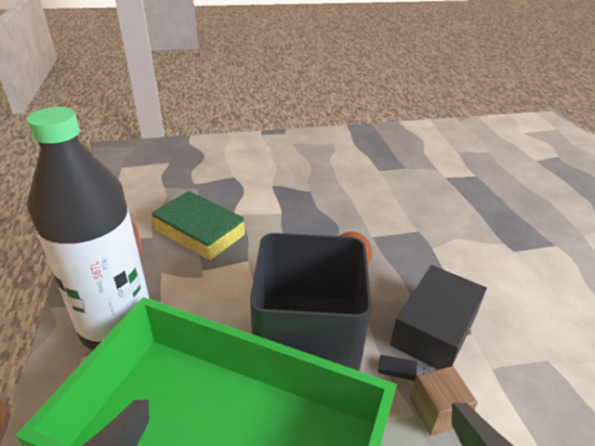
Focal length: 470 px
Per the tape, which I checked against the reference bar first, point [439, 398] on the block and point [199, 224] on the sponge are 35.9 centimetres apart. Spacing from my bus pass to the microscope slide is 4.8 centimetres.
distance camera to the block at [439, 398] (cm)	41.2
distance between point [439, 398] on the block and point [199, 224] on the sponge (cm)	35.9
